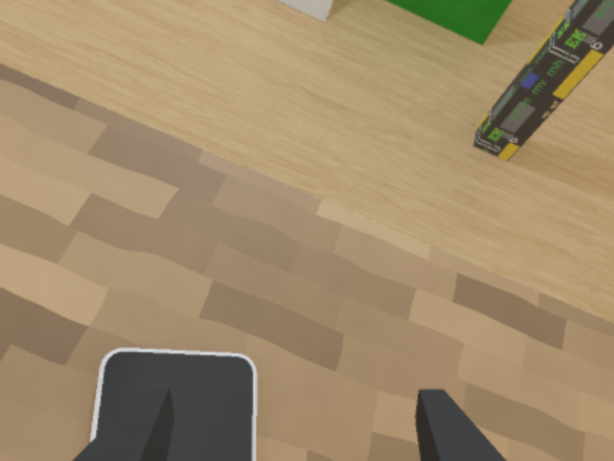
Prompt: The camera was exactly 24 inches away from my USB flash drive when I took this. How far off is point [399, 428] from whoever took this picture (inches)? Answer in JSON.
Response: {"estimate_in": 11.3}

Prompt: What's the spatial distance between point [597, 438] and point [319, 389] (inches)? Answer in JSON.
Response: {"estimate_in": 6.3}

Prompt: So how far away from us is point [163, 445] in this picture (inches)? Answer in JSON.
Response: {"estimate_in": 5.6}

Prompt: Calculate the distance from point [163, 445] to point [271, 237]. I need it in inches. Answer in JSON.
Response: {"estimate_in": 7.4}

